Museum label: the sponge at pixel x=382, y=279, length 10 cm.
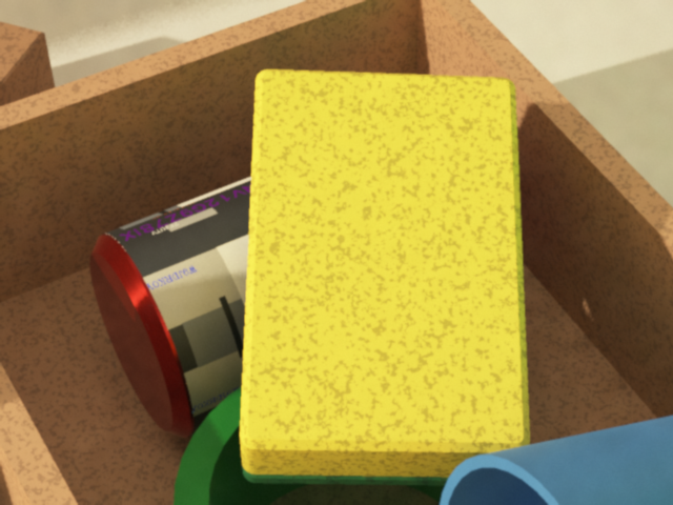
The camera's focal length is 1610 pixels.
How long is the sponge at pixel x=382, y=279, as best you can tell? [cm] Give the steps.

Real span = 10.0 cm (from the question)
Answer: 10.0 cm
